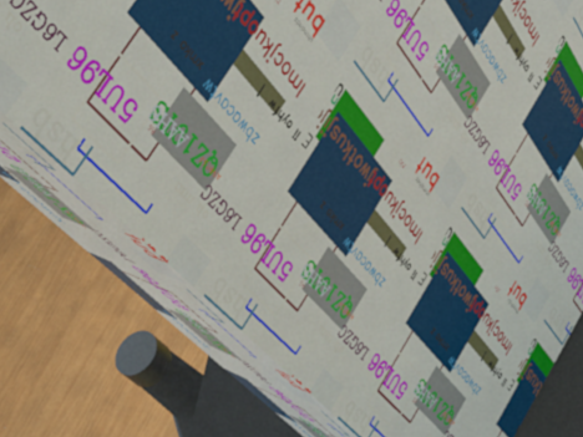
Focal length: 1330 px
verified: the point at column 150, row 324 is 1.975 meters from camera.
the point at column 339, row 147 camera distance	0.335 meters
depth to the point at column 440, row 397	0.397 meters
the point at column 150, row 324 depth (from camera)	1.975 meters
